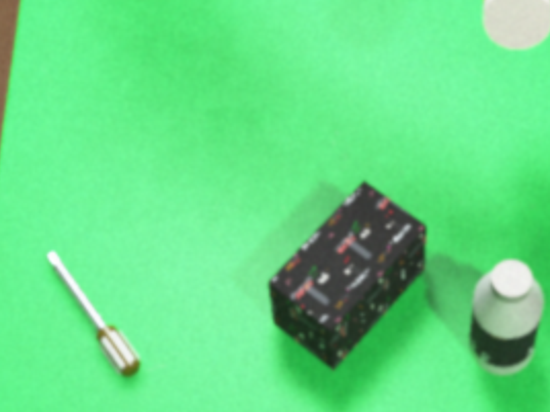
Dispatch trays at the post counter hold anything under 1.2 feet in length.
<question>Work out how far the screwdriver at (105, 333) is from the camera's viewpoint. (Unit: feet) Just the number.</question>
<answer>4.4</answer>
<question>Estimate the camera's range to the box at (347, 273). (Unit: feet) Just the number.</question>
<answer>4.2</answer>
